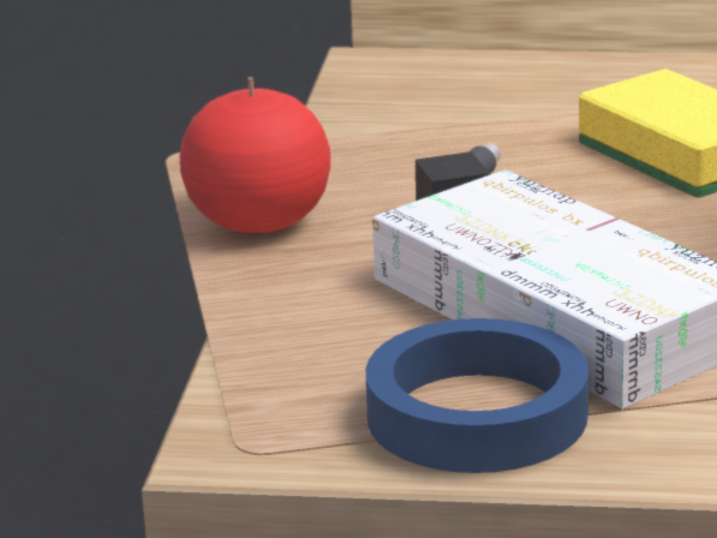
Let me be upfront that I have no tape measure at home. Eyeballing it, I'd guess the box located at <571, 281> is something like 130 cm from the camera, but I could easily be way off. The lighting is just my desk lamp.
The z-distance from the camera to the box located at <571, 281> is 100 cm.
